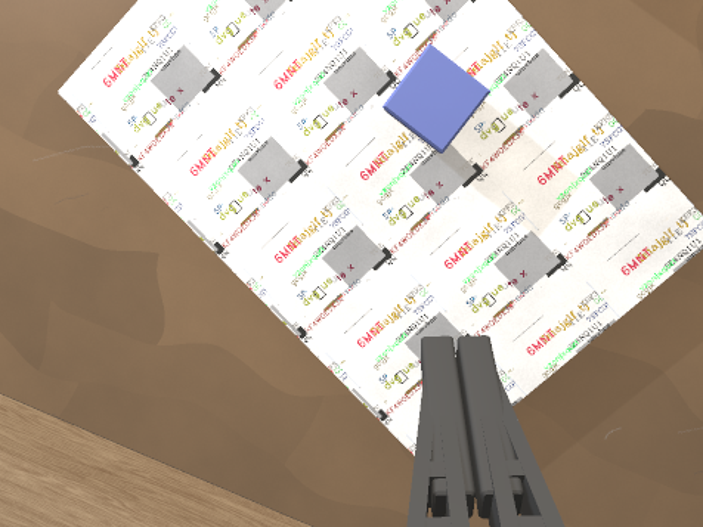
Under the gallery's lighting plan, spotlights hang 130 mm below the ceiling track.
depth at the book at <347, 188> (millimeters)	228
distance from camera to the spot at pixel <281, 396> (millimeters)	272
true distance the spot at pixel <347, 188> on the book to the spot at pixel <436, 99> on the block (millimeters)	55
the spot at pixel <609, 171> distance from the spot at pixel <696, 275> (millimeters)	69
